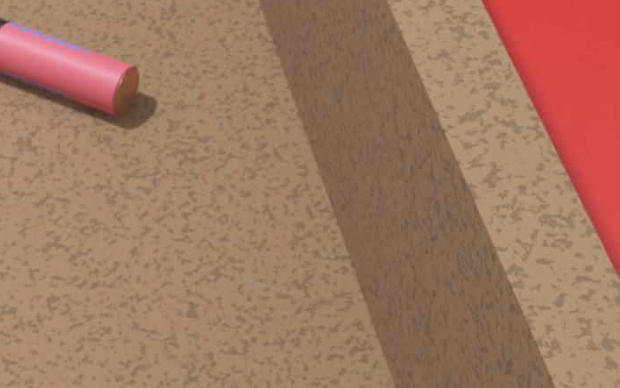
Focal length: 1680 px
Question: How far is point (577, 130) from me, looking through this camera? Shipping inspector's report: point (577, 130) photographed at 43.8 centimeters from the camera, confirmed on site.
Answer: 43.8 centimeters

